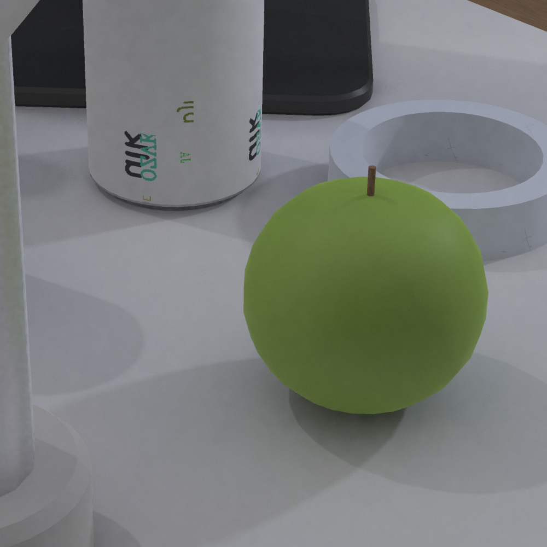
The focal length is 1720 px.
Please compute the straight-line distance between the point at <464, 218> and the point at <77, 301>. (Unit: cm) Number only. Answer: 15.4
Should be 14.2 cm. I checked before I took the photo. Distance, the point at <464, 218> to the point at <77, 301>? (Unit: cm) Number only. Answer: 14.2
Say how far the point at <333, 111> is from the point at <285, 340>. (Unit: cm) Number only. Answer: 23.7
